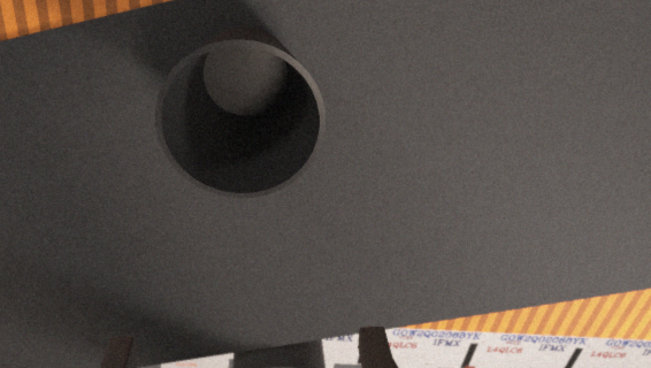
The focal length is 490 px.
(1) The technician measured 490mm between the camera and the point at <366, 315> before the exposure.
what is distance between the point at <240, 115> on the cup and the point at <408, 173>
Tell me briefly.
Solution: Straight line: 145mm.
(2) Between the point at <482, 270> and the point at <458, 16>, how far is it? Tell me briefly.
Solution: Straight line: 237mm.
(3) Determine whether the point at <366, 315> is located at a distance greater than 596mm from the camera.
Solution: no
